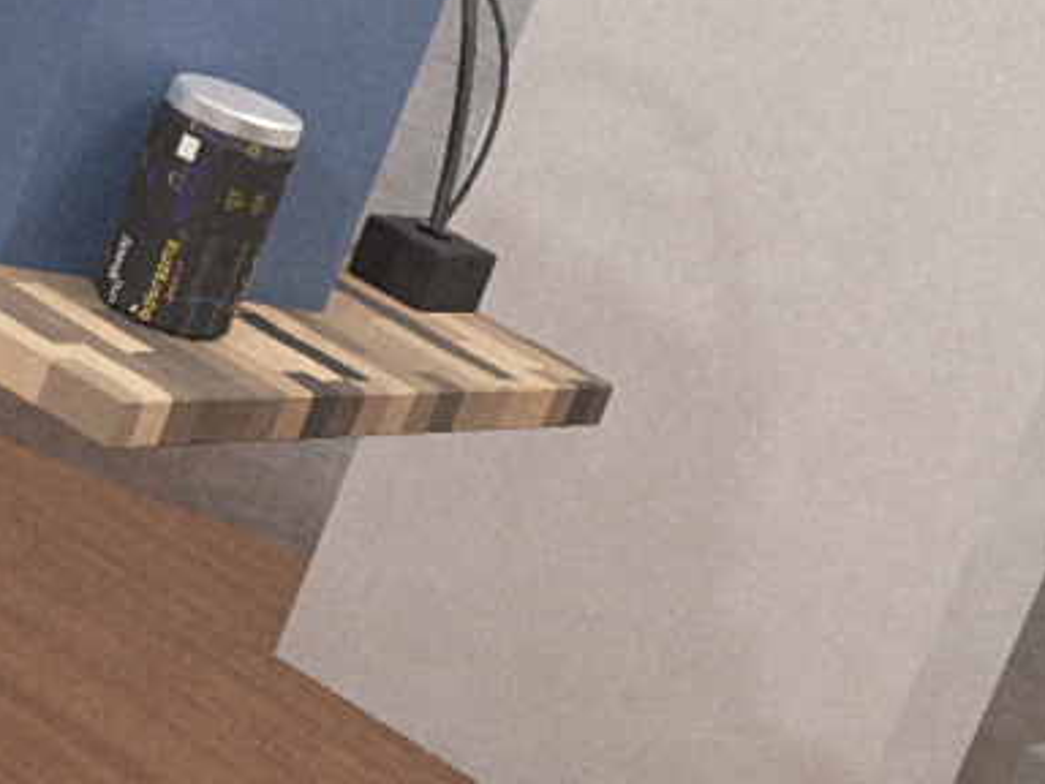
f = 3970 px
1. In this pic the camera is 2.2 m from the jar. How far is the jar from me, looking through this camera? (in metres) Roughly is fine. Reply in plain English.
The distance between the lens and the jar is 2.2 m.
